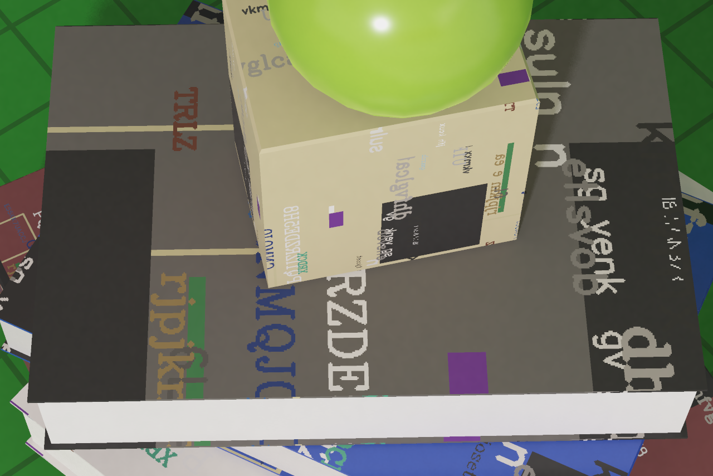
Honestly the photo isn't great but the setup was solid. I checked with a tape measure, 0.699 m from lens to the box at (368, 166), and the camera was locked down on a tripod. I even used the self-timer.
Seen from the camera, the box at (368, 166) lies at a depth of 0.699 m.
